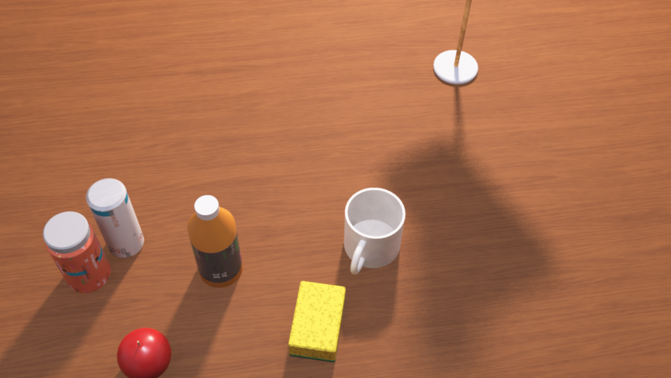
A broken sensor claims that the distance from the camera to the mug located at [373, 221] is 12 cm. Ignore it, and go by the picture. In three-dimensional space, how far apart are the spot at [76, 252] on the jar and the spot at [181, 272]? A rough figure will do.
16 cm
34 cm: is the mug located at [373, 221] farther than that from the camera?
Yep
